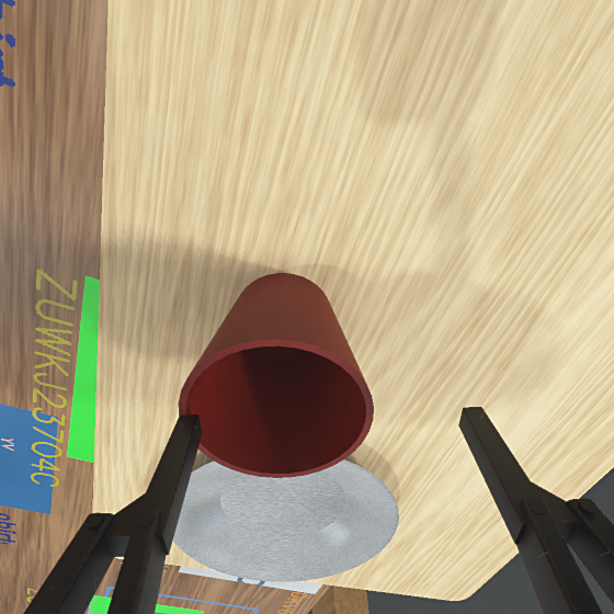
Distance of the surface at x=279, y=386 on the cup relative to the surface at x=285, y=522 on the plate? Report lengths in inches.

6.9

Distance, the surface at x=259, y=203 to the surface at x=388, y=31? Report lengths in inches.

3.4

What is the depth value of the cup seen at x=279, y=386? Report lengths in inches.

8.4

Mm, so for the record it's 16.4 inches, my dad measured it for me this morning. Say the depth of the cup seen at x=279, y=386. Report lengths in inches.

16.4

